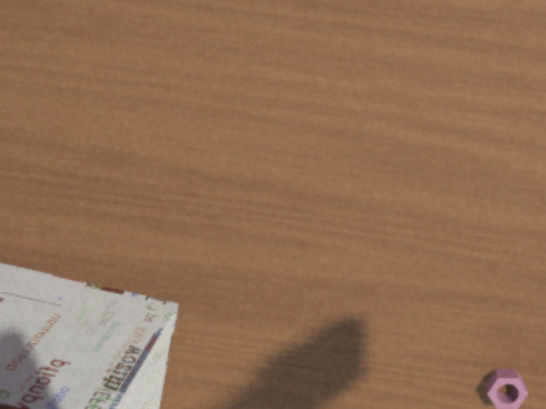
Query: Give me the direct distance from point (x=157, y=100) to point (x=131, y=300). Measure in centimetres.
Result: 5.5 centimetres.
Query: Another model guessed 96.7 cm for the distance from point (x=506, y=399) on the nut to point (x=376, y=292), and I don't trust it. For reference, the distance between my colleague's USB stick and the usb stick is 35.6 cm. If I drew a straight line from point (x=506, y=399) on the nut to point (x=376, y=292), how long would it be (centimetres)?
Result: 4.8 centimetres.
